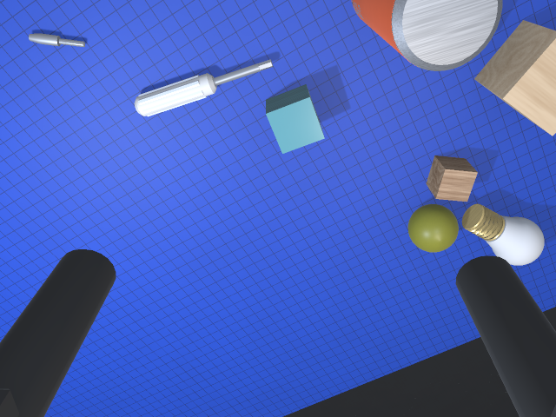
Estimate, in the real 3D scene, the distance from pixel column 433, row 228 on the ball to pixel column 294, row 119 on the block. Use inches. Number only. 6
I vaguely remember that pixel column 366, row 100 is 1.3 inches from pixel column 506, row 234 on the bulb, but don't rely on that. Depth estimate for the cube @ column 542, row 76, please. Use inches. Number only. 12.6
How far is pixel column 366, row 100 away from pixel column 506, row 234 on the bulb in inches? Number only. 6.7
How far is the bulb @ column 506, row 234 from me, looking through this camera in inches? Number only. 15.9
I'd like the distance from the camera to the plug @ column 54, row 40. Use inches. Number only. 13.5
